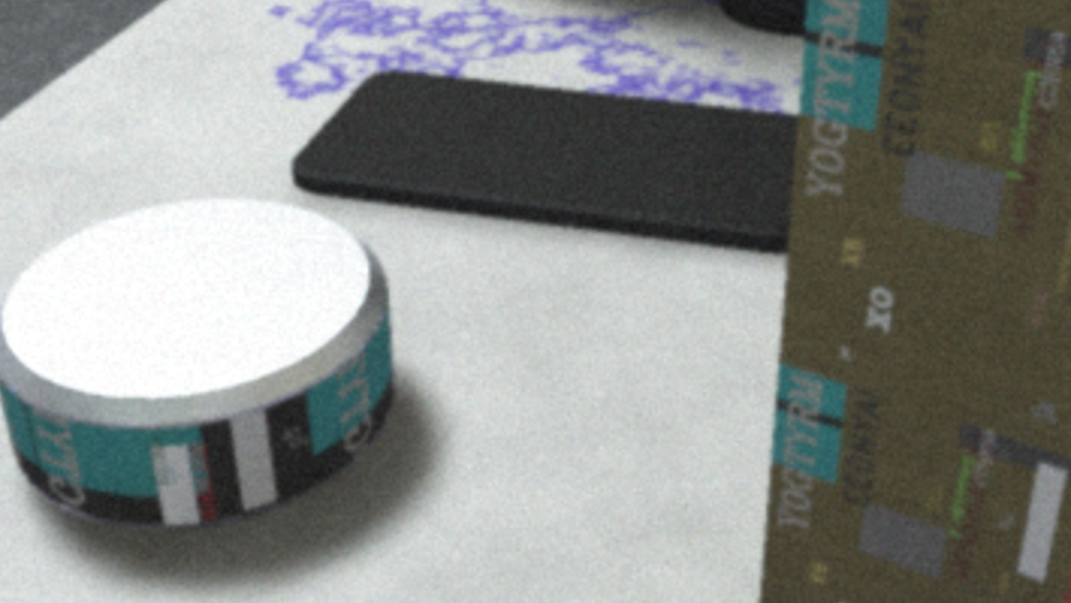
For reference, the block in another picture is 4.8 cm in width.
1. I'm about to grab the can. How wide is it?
It measures about 7.9 cm.
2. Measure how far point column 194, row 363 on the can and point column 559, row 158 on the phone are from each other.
Straight line: 15.7 cm.
